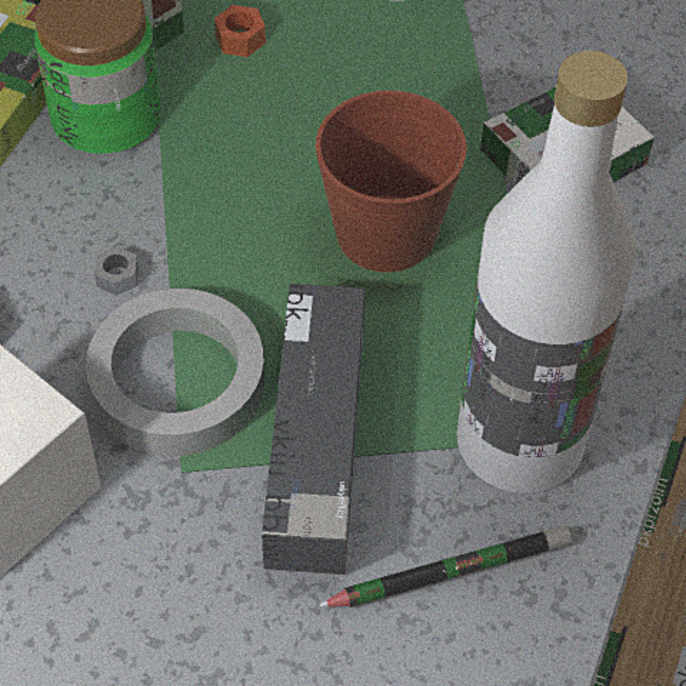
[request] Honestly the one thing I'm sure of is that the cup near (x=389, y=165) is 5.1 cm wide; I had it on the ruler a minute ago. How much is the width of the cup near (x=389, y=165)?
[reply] 5.1 cm
